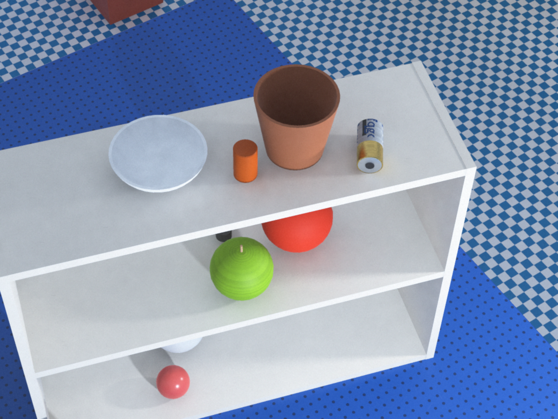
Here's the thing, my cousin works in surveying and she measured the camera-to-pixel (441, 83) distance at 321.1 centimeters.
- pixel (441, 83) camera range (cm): 321.1
